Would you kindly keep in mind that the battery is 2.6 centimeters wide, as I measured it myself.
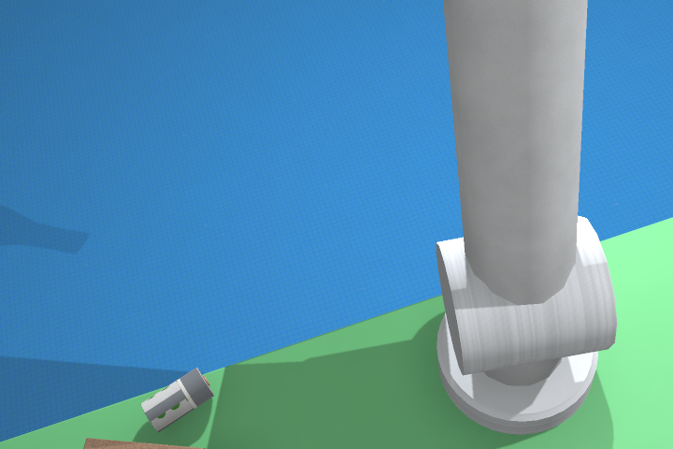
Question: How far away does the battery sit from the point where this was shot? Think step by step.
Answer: True size ≈ 2.6 cm (as stated)
Opposite edges: (168, 385), (186, 413)
Size in the image = √((186 - 168)² + (413 - 385)²) = 33 px
Focal length ≈ 810 px
Distance = focal length × true size / size in the image = 810 × 2.6 / 33 = 63.8 cm
